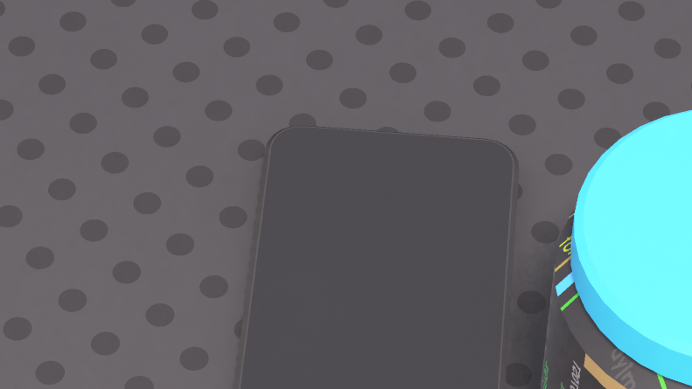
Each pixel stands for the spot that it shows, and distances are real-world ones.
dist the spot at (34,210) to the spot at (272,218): 0.07 metres
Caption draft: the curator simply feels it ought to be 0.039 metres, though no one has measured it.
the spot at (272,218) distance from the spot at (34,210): 0.07 metres
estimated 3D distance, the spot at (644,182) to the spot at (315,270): 0.161 metres
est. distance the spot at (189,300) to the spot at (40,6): 0.12 metres
